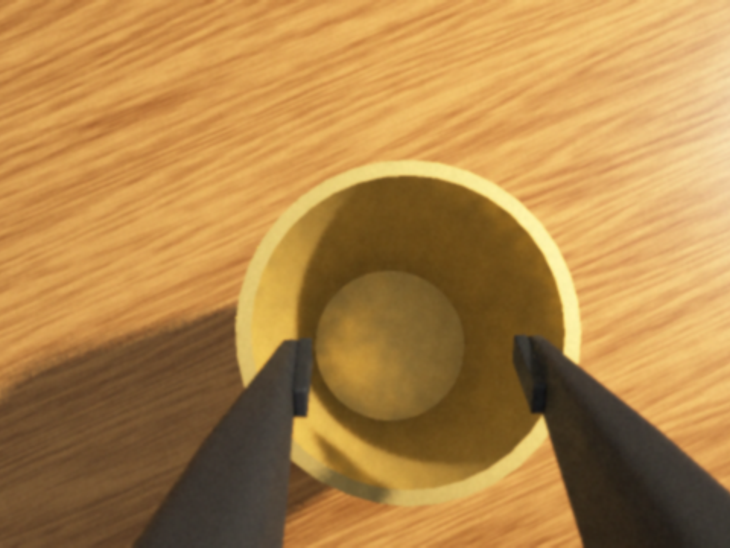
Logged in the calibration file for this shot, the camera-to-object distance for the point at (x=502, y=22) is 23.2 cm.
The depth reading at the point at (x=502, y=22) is 23.2 cm.
